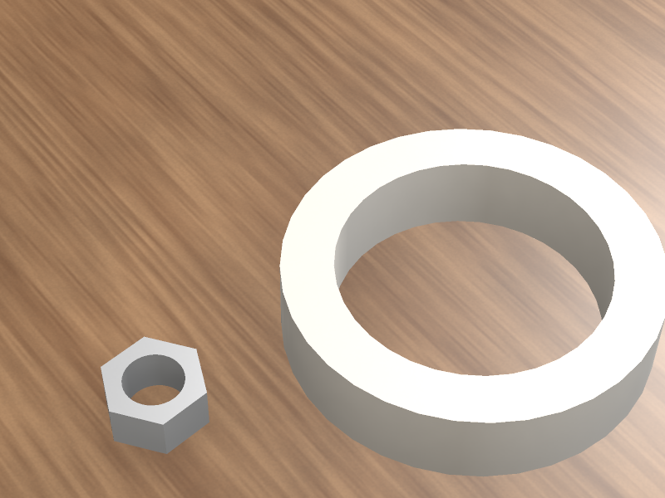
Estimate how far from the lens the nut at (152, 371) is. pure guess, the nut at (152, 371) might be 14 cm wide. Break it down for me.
Actual span ≈ 2.6 cm
Opposite edges: (107, 404), (205, 386)
Apparent span = √((205 - 107)² + (404 - 386)²) = 100 px
Focal length ≈ 1580 px
Depth = focal length · actual span / apparent span = 1580 · 2.6 / 100 = 41.1 cm
